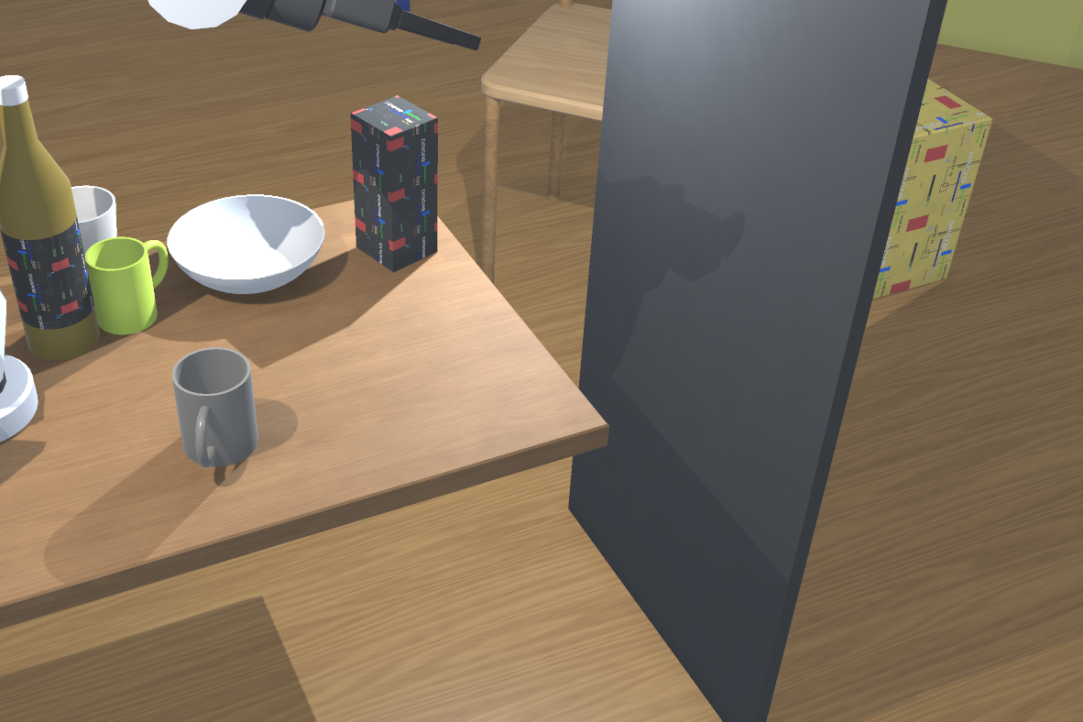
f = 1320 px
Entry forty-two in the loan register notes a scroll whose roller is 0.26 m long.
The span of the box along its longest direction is 0.19 m.
